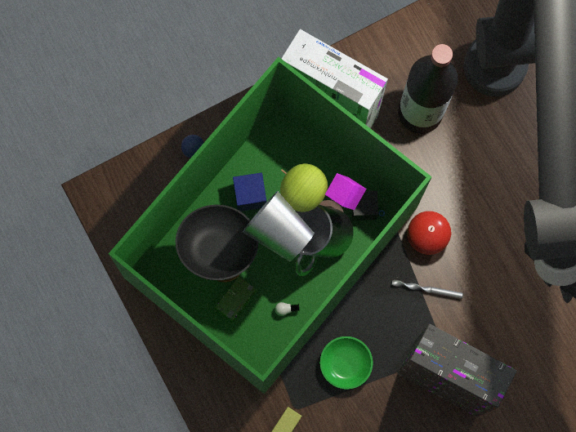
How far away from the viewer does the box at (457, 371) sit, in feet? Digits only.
6.6
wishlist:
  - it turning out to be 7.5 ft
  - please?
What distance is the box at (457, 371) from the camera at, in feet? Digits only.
6.6
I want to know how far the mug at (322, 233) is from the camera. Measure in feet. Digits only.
7.3
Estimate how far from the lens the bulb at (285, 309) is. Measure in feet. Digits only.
7.2
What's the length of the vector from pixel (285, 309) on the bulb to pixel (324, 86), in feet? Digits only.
1.2
